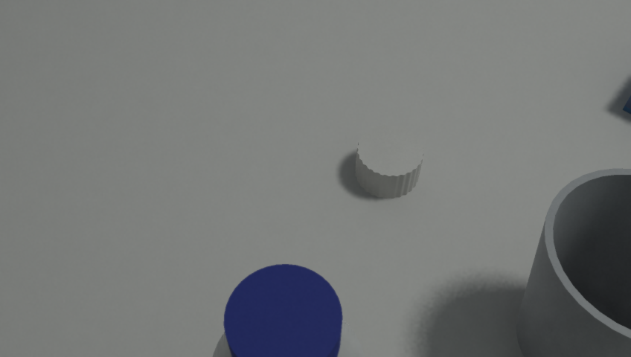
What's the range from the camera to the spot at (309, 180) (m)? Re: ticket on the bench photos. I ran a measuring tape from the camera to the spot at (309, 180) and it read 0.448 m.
0.448 m.
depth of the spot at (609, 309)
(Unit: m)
0.382 m.
